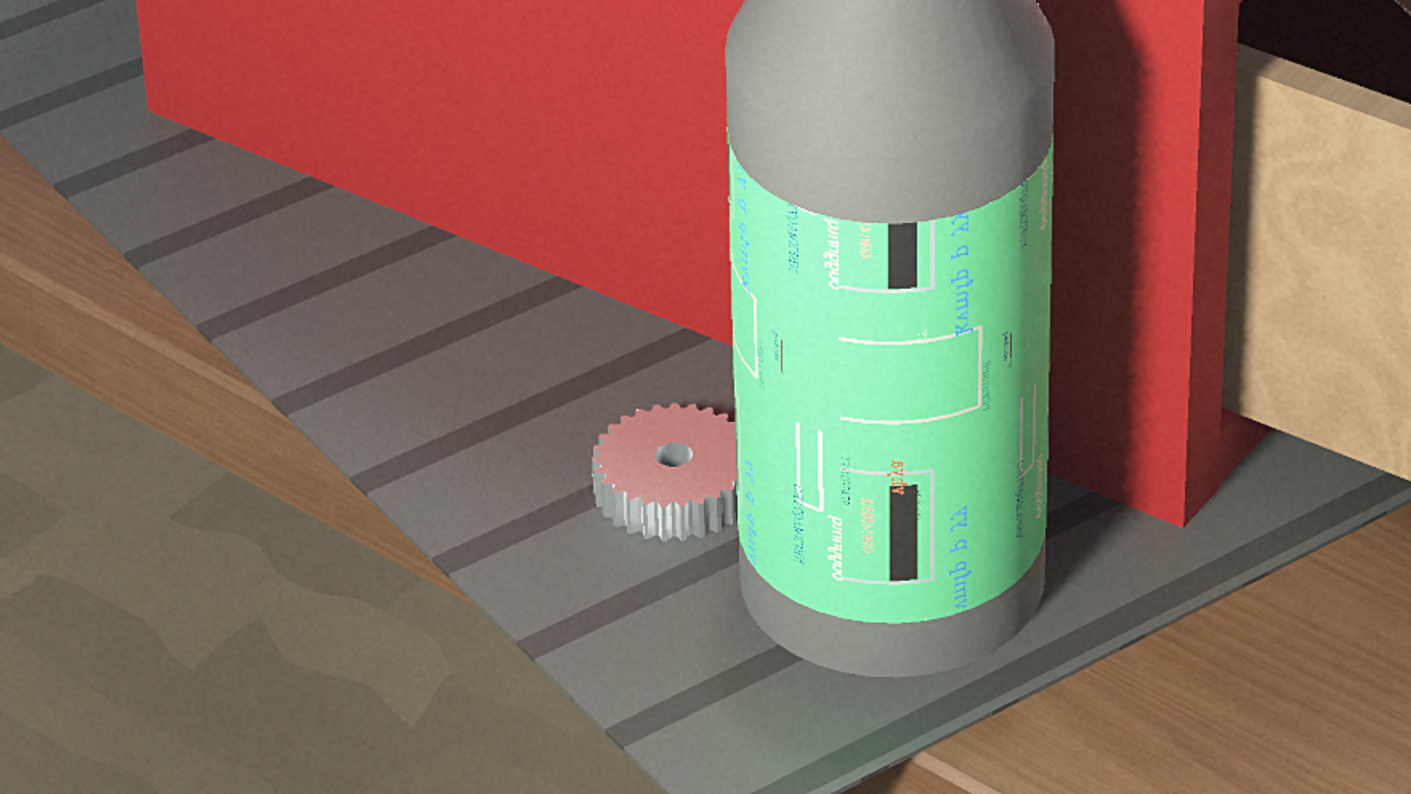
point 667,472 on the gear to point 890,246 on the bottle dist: 12.6cm
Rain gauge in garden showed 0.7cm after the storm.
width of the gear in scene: 3cm
